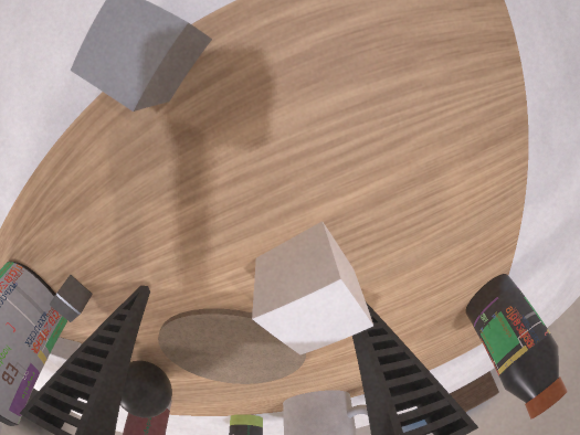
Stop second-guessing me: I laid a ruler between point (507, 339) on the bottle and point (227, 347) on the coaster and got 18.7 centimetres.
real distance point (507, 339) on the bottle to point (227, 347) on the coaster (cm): 18.7
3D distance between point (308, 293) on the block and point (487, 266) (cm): 14
